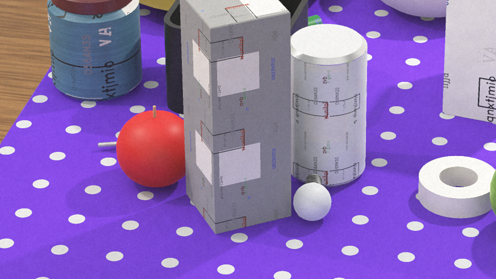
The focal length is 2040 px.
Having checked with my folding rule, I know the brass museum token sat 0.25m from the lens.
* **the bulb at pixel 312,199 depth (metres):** 1.63
